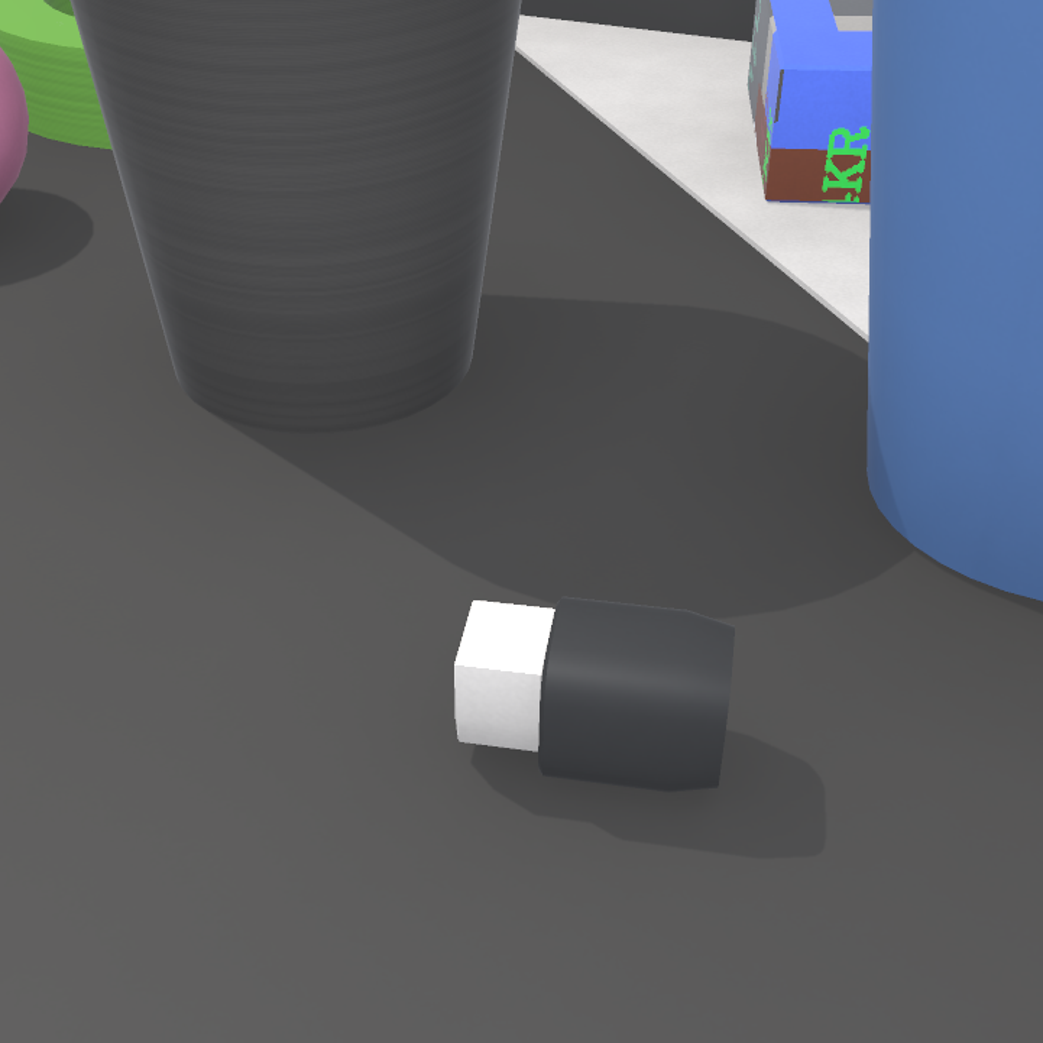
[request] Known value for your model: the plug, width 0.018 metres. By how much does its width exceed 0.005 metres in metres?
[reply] 0.013
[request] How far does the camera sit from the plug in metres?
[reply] 0.148
